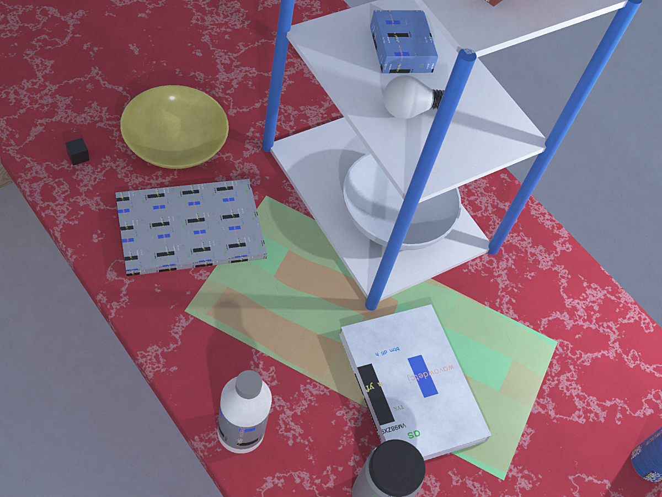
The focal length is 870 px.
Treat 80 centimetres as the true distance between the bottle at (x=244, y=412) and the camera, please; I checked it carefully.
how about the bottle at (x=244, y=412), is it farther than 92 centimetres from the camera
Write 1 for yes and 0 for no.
0
